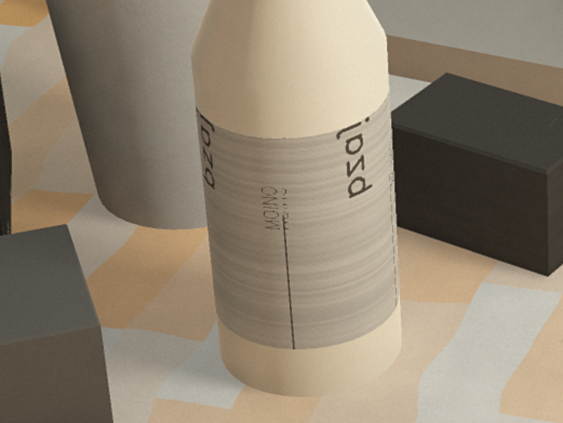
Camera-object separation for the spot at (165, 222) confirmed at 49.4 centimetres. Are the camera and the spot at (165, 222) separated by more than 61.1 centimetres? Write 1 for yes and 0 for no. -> 0
